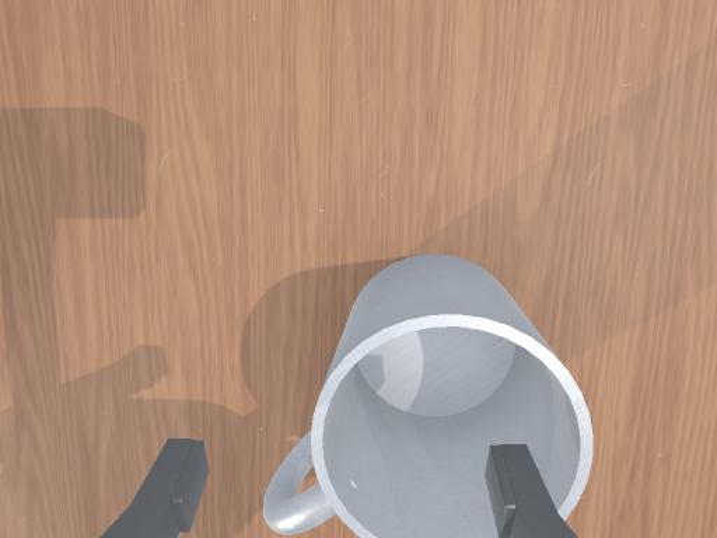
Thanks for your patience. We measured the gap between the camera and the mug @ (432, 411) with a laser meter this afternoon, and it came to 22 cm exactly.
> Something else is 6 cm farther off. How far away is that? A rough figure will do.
28 cm.
